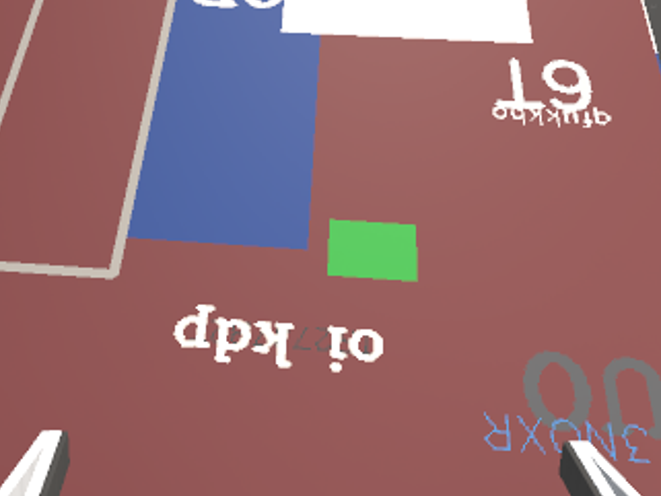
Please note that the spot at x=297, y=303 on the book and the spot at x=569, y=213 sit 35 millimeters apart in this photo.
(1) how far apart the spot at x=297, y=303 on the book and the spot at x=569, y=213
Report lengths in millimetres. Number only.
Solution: 35
